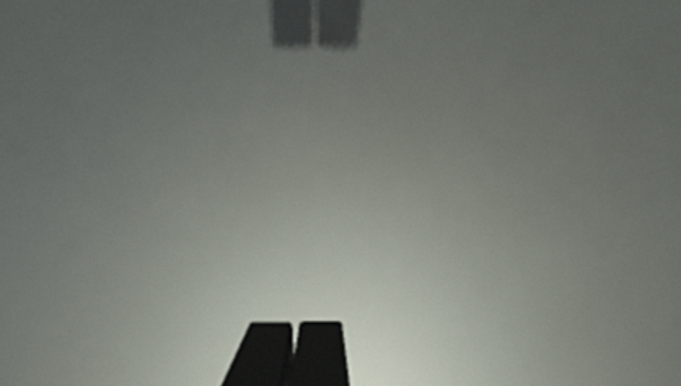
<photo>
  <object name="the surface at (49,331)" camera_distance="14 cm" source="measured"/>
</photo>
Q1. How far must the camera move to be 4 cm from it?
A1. 10 cm

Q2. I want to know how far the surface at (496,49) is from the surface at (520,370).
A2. ~6.2 cm

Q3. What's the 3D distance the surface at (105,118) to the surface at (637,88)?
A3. ~8.7 cm

